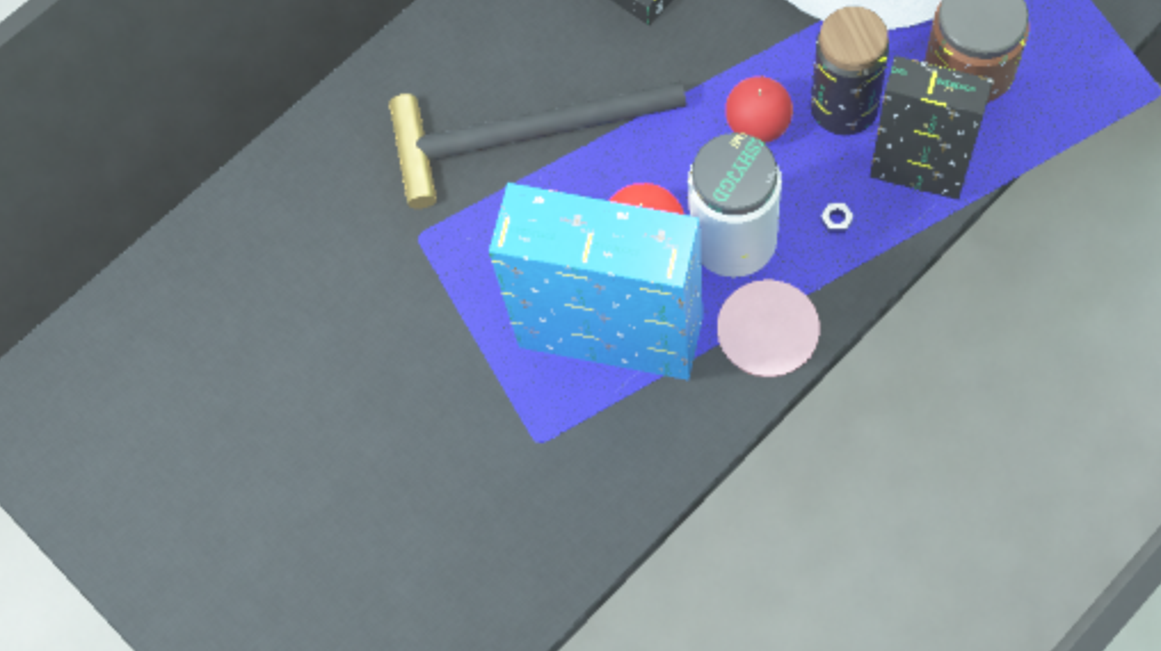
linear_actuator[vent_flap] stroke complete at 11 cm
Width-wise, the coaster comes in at 9 cm.
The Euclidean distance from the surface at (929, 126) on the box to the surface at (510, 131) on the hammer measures 40 cm.
